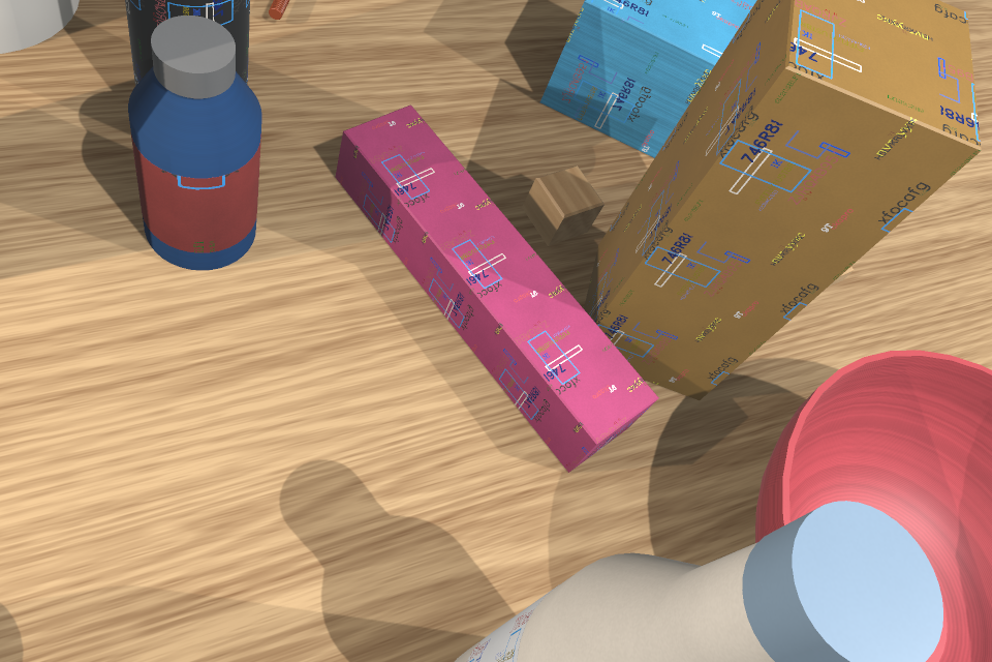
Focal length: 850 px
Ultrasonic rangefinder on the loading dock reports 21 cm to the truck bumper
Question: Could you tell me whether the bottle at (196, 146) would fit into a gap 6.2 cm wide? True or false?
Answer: true

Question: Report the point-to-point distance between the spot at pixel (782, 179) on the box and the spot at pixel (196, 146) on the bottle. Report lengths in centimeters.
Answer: 22.4 cm

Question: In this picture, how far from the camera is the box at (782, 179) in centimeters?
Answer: 30.8 cm

